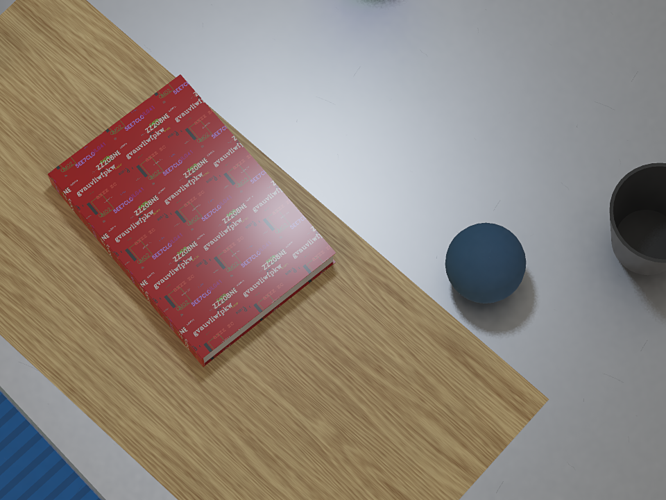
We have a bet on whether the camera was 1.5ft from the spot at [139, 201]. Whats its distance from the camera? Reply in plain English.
Close to 5.1ft.
